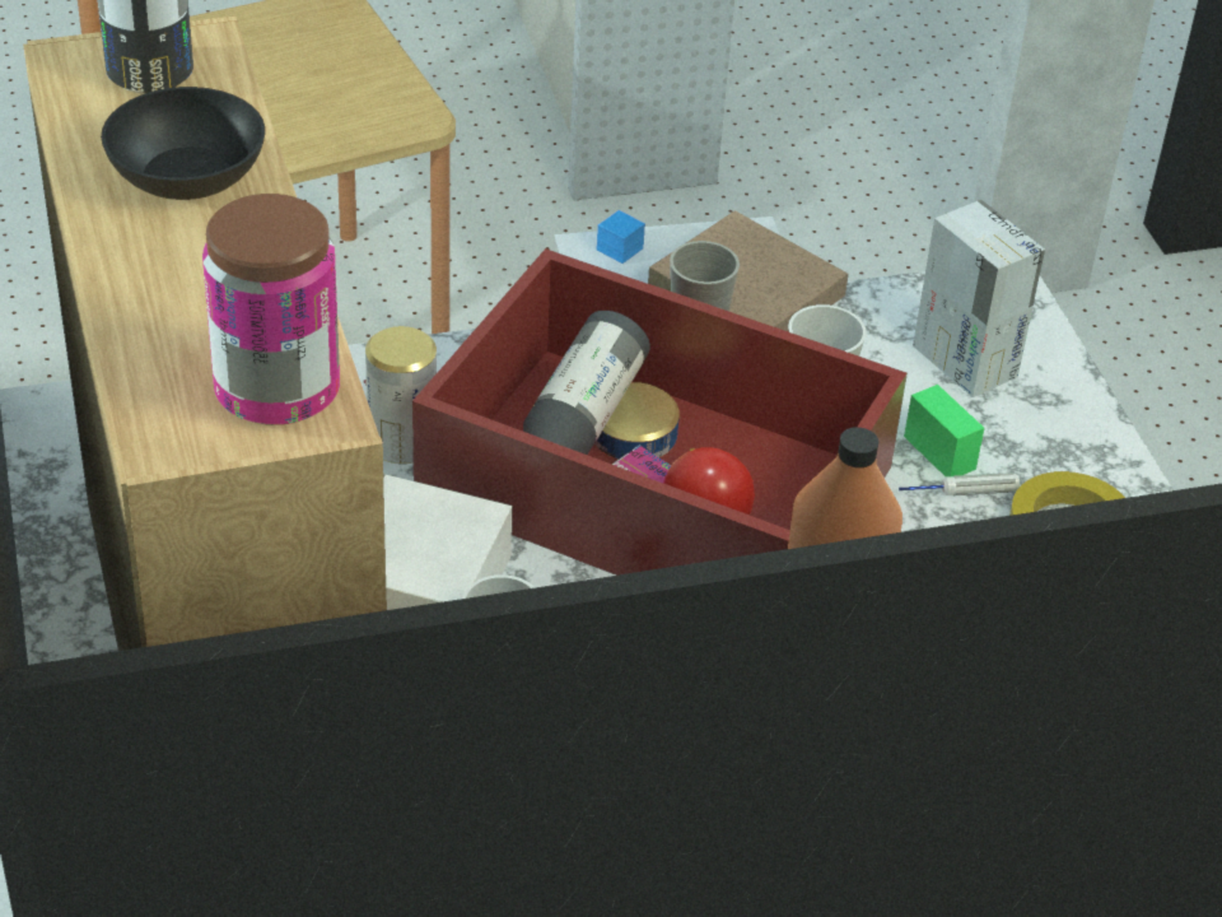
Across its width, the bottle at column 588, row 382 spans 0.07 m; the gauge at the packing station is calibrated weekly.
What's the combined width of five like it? 0.35 m.
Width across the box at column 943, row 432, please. Roughly 0.07 m.
